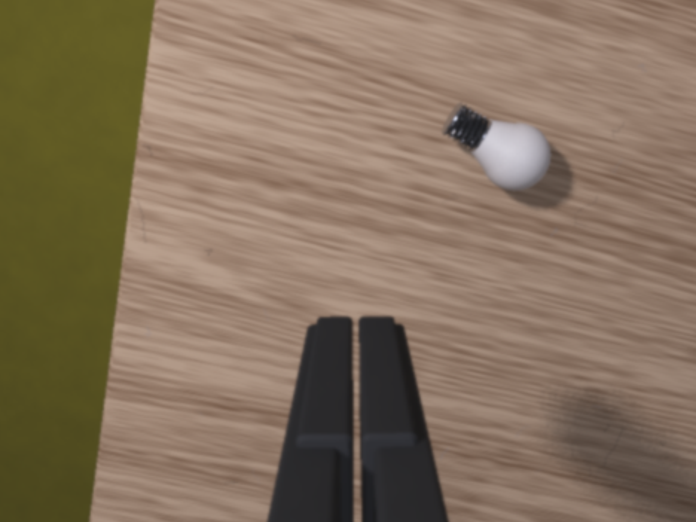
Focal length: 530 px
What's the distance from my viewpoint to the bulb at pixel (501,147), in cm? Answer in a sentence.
The camera sees the bulb at pixel (501,147) at a depth of 16.8 centimetres.
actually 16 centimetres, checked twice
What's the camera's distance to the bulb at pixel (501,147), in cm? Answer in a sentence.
The camera is separated from the bulb at pixel (501,147) by 16 centimetres.
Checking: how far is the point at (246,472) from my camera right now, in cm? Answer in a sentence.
The z-distance from the camera to the point at (246,472) is 21.4 centimetres.
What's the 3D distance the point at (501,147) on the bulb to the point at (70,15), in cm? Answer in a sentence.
A straight line from the point at (501,147) on the bulb to the point at (70,15) would be 90.5 centimetres long.
